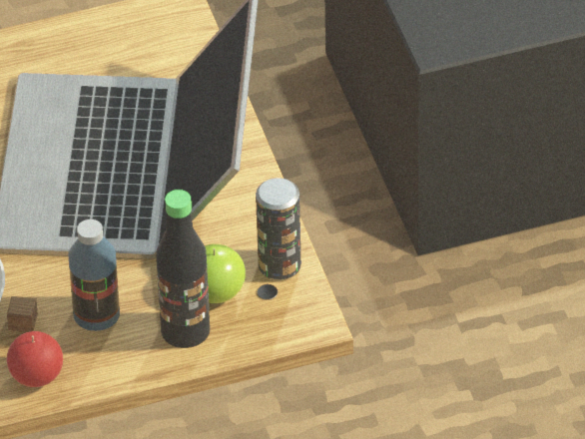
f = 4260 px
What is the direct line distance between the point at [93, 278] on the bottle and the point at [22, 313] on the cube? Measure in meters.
About 0.11 meters apart.
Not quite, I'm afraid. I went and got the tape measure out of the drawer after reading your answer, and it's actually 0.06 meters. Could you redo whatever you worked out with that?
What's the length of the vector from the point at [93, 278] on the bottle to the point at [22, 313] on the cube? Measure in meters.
It comes to 0.06 meters.
